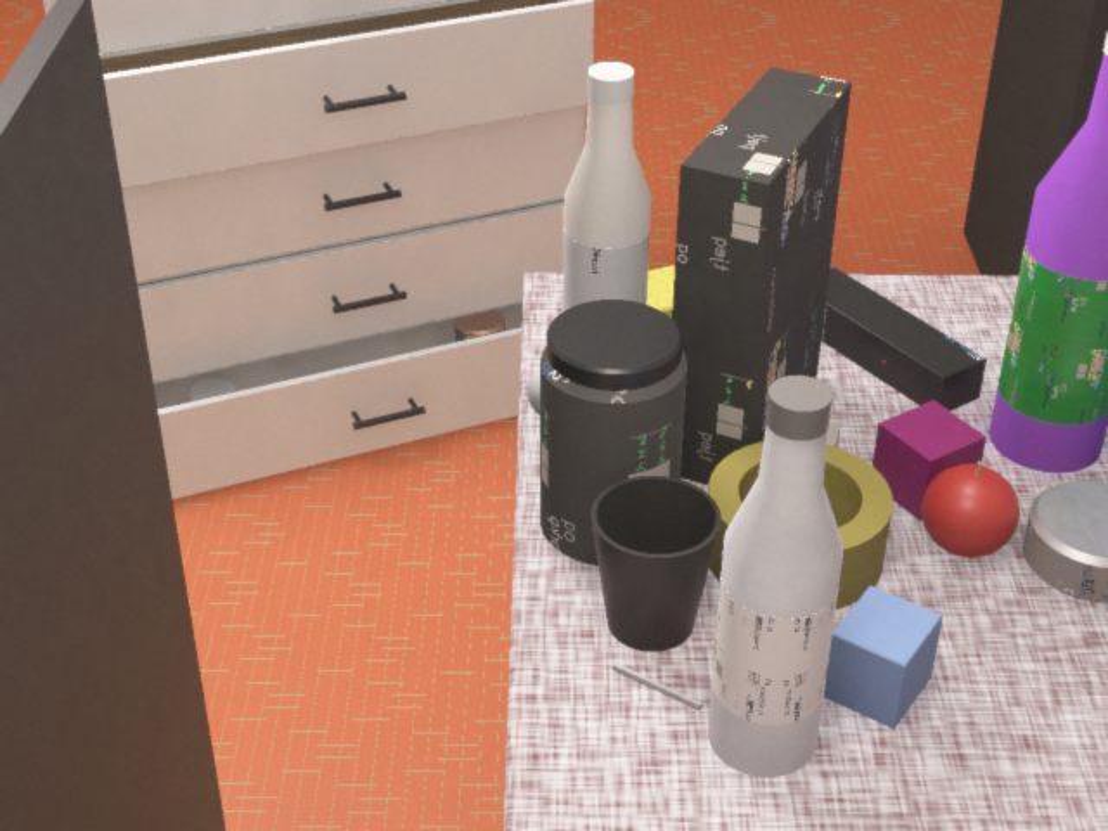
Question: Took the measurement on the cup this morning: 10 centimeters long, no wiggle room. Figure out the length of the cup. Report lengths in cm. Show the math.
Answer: True size = 10.0 cm, as given
So the length is 10.0 cm.
